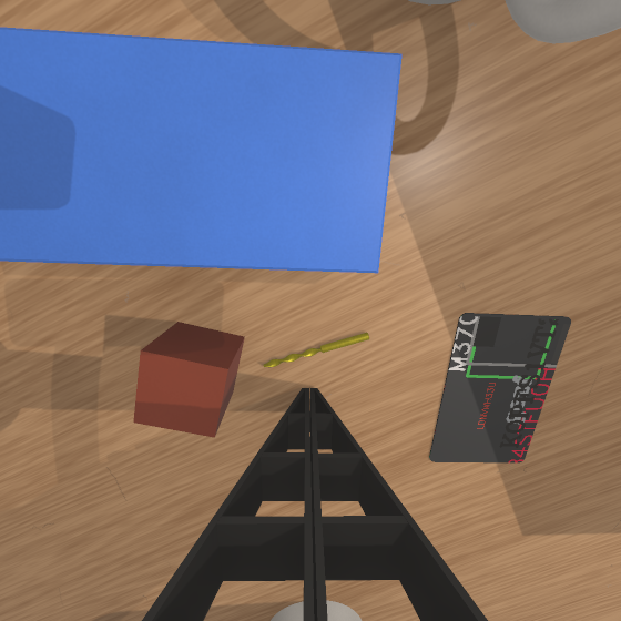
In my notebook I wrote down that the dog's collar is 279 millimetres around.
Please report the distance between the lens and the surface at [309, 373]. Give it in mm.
around 134 millimetres
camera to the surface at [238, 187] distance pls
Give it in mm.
around 74 millimetres
